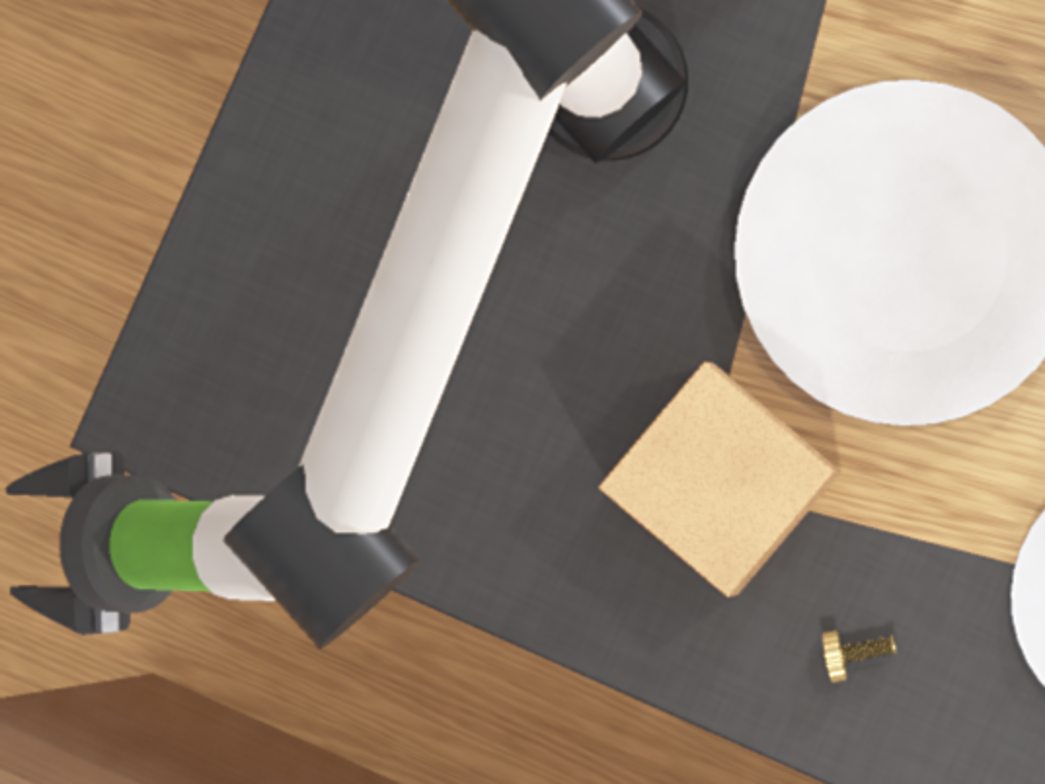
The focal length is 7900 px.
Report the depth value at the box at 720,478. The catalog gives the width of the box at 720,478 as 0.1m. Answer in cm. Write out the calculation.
True size ≈ 10.0 cm (as stated)
Endpoints: (654, 424), (787, 536)
Apparent size = √((787 − 654)² + (536 − 424)²) = 174 px
Distance = focal length × true size / apparent size = 7900 × 10.0 / 174 = 454.0 cm
